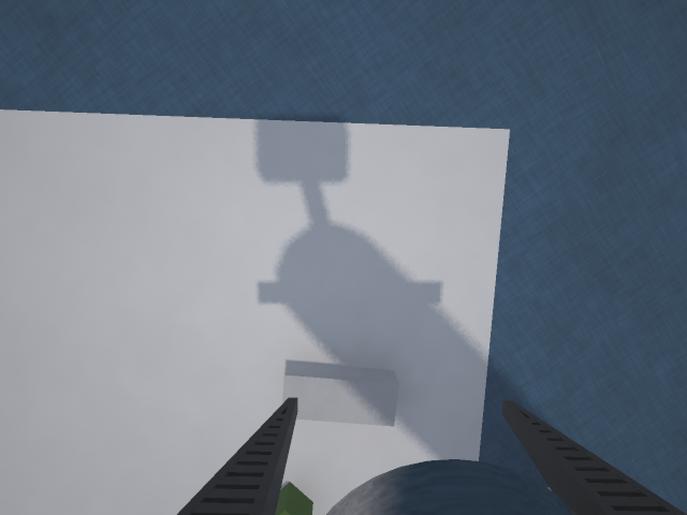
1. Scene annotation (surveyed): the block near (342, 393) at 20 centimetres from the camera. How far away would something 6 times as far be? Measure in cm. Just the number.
120
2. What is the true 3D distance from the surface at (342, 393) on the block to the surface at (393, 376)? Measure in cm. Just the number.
3.3
